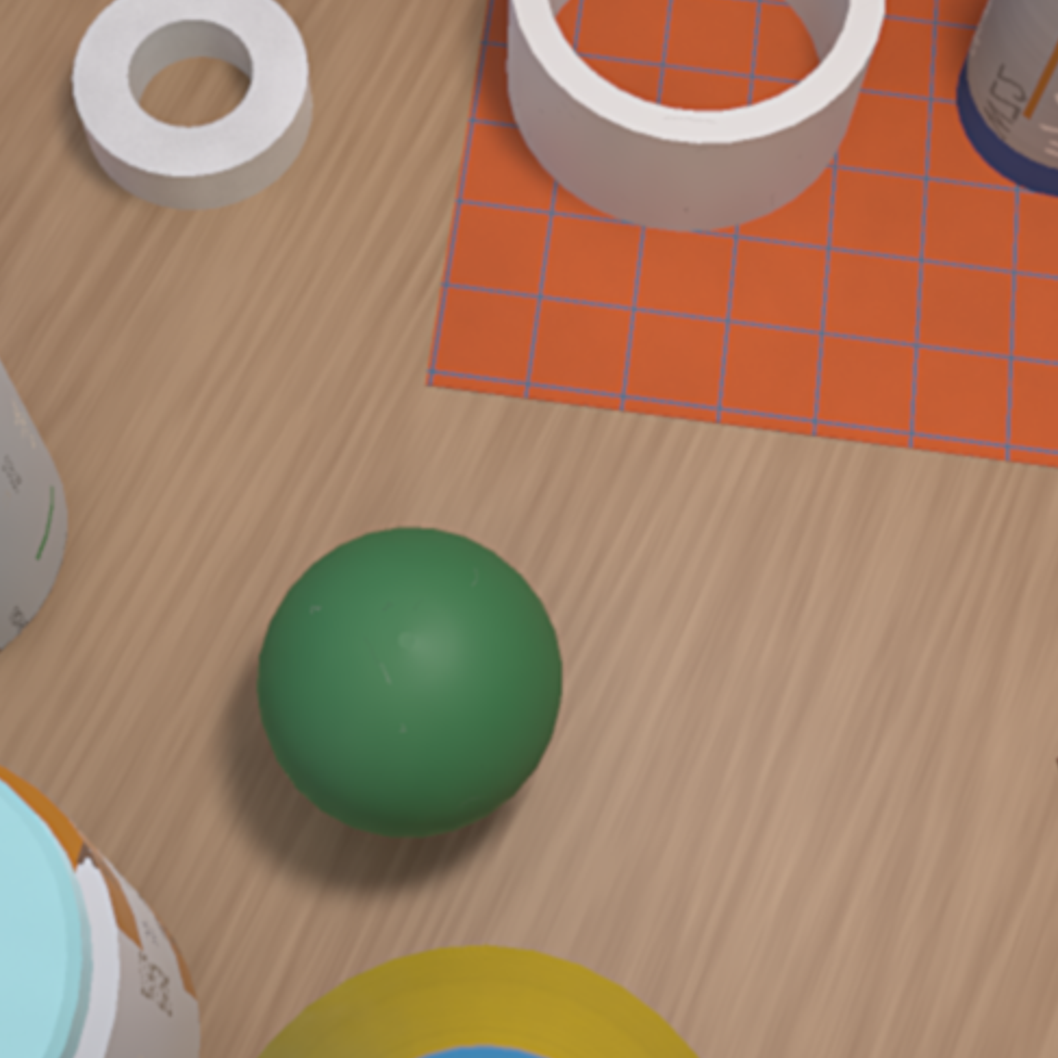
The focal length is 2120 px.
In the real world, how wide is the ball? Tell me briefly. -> Probably around 6.4 cm.
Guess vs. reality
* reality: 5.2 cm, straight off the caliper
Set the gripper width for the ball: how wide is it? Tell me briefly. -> 5.2 cm, as you mentioned.
